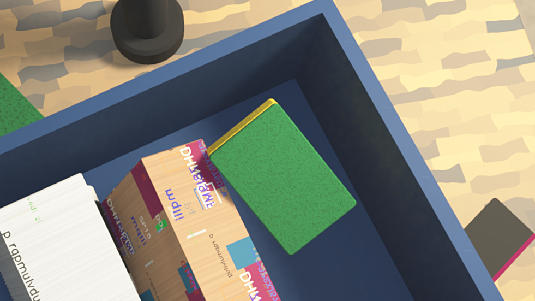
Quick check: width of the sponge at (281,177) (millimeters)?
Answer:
69 millimetres
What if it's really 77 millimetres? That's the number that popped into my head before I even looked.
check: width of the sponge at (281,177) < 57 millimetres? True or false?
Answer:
false
